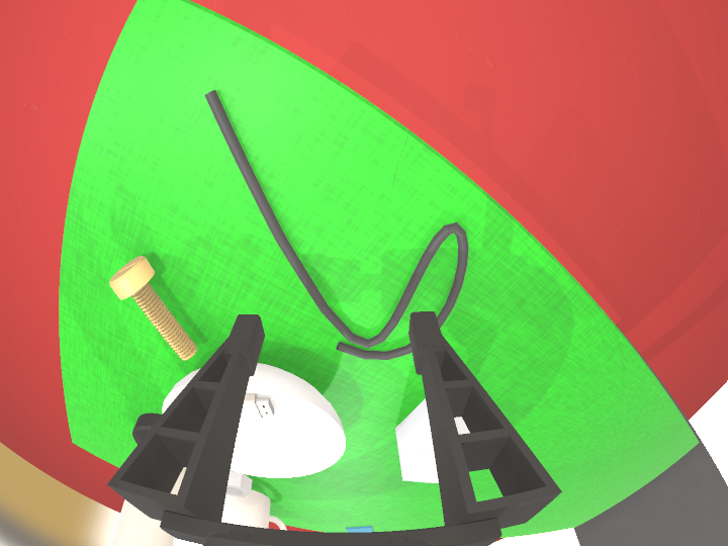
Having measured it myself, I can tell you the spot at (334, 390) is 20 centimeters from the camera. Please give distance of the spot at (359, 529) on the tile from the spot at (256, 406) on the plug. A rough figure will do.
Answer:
approximately 32 centimeters
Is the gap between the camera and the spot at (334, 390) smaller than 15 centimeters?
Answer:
nope
